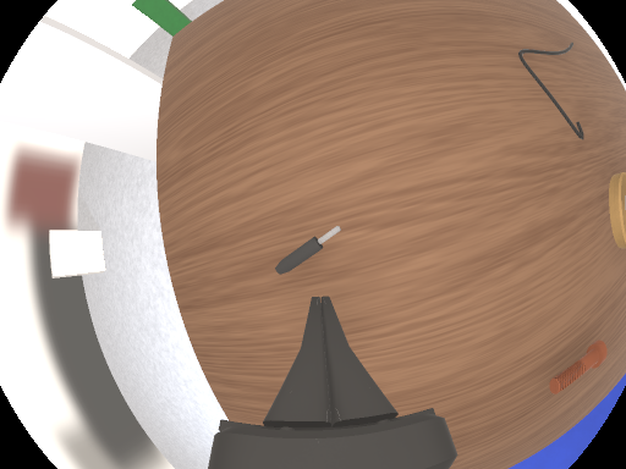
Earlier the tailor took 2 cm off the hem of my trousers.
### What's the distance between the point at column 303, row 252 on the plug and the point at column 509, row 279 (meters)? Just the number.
0.162

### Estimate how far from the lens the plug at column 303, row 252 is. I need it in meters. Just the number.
0.148

